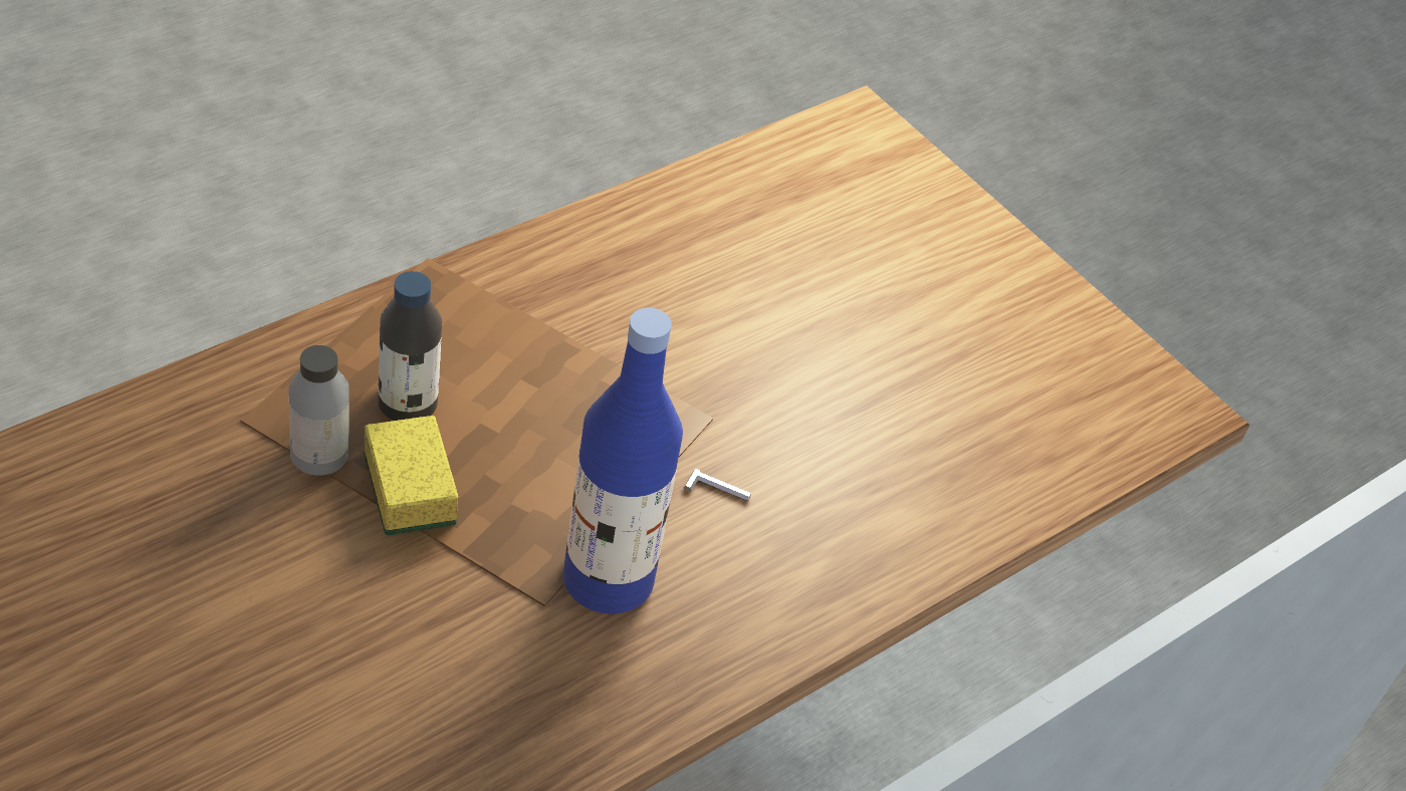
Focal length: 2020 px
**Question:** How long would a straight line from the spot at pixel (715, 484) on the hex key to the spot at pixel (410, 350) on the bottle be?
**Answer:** 0.29 m

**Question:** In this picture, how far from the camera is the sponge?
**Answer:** 1.66 m

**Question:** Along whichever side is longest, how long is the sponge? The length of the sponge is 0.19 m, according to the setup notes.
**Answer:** 0.19 m

